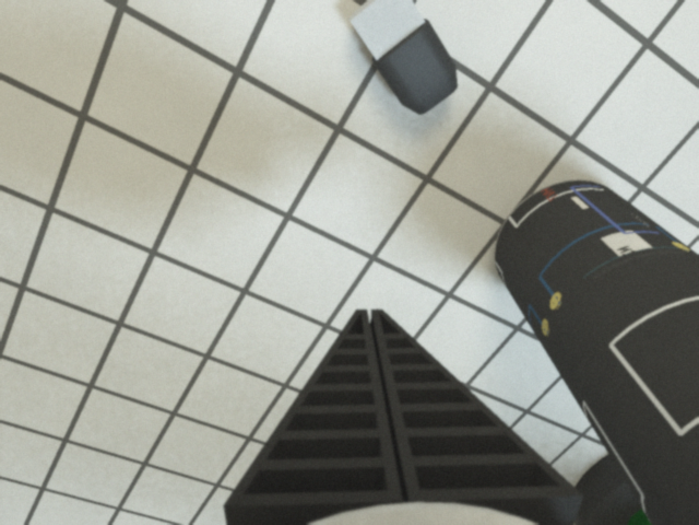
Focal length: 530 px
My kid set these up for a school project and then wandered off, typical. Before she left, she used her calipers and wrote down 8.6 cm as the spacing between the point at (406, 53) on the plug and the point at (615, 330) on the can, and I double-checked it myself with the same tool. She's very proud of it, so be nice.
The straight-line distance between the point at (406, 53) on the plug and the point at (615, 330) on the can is 8.6 cm.
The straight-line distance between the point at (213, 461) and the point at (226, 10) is 17.9 cm.
